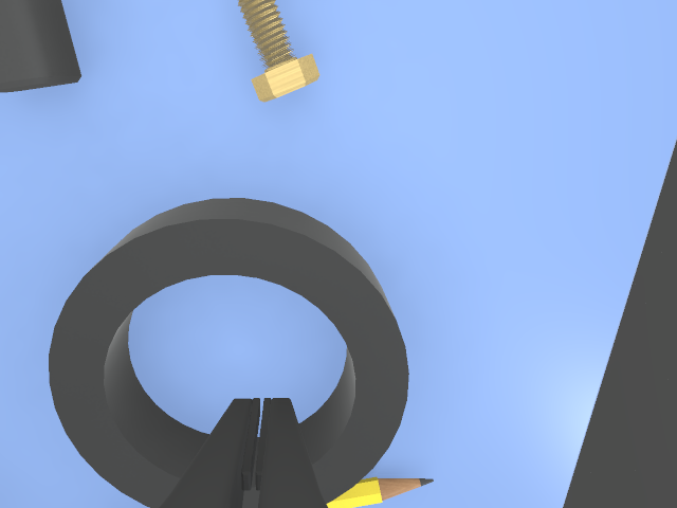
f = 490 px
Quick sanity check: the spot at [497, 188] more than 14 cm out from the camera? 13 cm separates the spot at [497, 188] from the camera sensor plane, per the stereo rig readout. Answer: no
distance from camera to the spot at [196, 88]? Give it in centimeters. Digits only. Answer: 11.4
